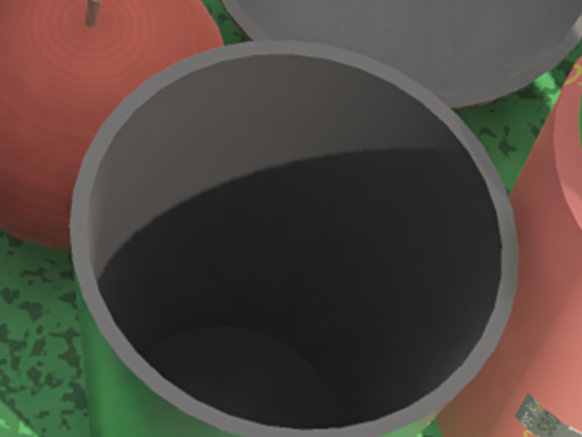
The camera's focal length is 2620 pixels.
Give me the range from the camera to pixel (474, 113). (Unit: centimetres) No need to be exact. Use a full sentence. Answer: The z-distance from the camera to pixel (474, 113) is 60cm.
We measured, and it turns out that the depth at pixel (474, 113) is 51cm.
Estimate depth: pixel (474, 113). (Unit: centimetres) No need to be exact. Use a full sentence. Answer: The distance between the lens and pixel (474, 113) is 51cm.
